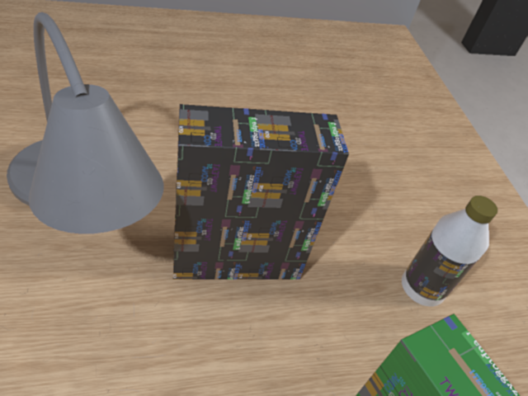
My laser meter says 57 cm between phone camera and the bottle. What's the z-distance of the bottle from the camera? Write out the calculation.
Distance = 57.0 cm (your figure)
No estimate is needed, so the answer is 57.0 cm.
